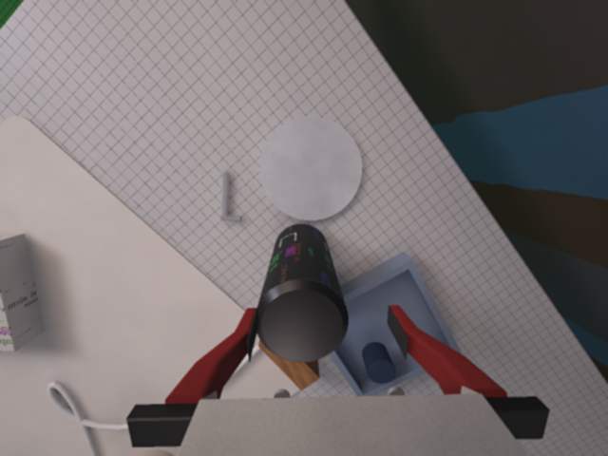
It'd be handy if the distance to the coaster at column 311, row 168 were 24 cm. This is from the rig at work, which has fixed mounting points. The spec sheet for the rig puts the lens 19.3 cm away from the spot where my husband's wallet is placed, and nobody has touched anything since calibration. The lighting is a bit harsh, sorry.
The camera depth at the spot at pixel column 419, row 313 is 30.3 cm.
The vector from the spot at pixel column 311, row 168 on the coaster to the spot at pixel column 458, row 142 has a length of 32.1 cm.
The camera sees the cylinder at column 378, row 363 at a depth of 28.2 cm.
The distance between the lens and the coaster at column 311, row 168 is 26.2 cm.
